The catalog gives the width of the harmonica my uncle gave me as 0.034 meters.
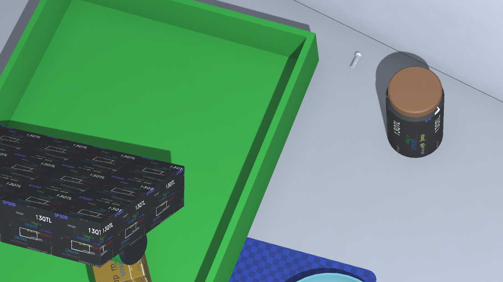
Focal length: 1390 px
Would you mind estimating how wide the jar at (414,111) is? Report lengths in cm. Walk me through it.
Depth ≈ 183.8 cm
Endpoints: (386, 112), (443, 112)
Apparent size = 443 - 386 = 57 px
Physical size = depth · apparent size / focal length = 183.8 · 57 / 1390 = 7.5 cm
